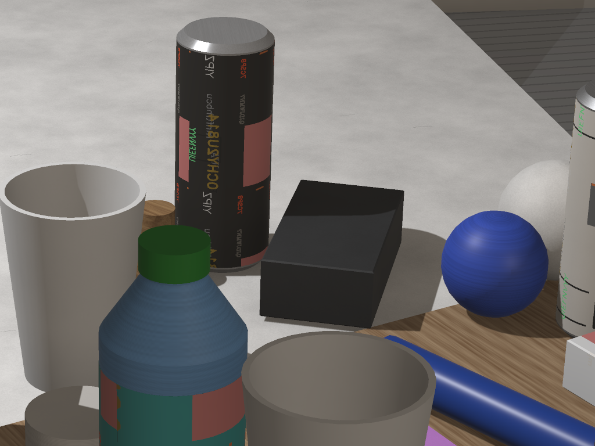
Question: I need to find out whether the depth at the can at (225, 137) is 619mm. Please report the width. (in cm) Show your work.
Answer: Distance from the camera: about 114.9 cm
Opposite edges: (175, 144), (271, 145)
Span in the image = sqrt((271 - 175)^2 + (145 - 144)^2) = 96 px
Focal length: about 2110 px
Real span = distance from the camera * span in the image / focal length = 114.9 * 96 / 2110 = 5.2 cm
